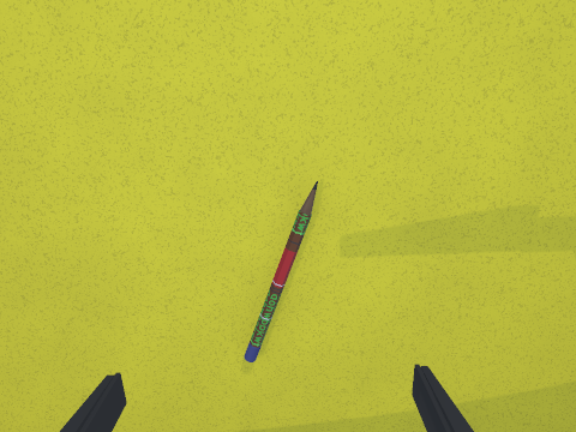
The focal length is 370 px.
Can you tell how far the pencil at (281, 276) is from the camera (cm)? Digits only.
22.9
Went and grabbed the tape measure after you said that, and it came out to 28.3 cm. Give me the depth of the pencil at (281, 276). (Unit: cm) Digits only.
28.3
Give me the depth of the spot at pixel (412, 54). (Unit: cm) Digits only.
24.4
